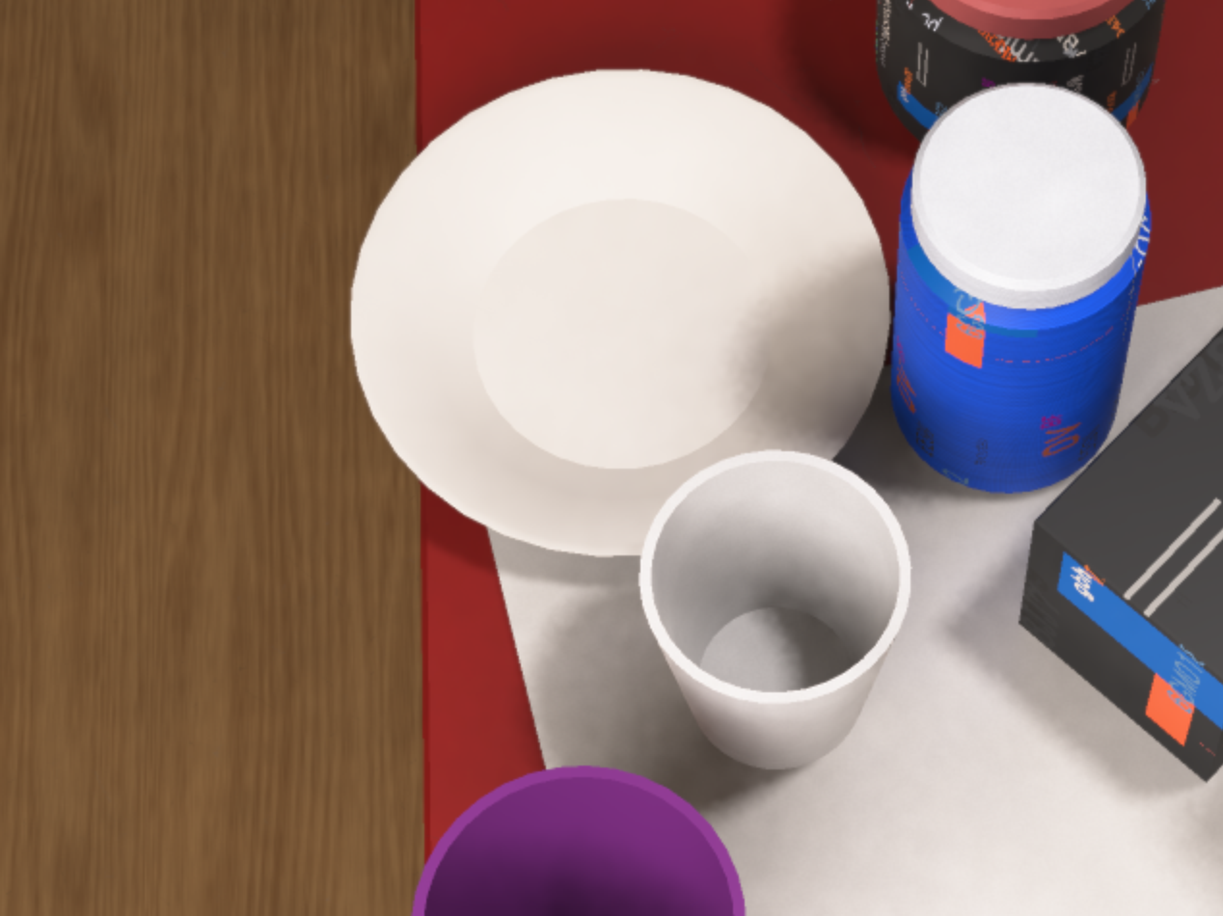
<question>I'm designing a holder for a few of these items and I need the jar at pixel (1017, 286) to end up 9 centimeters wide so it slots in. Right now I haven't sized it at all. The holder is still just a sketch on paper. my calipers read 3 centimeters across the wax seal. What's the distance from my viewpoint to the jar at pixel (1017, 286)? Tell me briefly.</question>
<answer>About 99.8 centimeters from the camera.</answer>
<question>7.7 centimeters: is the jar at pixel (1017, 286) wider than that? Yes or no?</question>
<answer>No.</answer>
